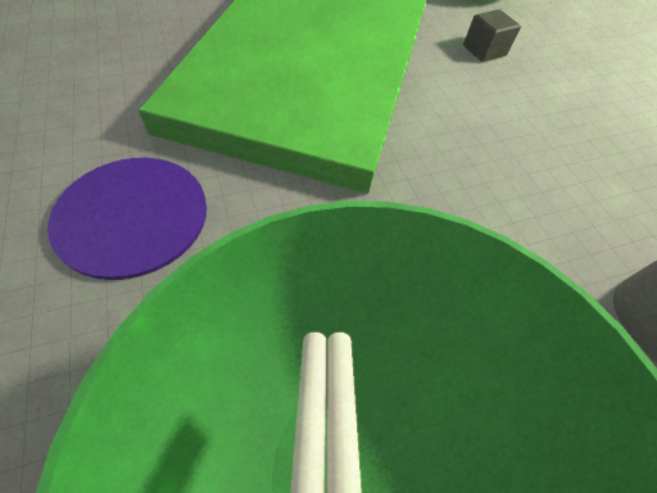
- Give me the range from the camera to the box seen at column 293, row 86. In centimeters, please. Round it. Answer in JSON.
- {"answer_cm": 27}
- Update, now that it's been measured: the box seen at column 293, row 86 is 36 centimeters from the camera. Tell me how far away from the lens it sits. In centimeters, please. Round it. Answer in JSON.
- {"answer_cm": 36}
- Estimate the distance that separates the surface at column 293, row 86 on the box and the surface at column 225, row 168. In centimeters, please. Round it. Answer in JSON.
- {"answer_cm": 10}
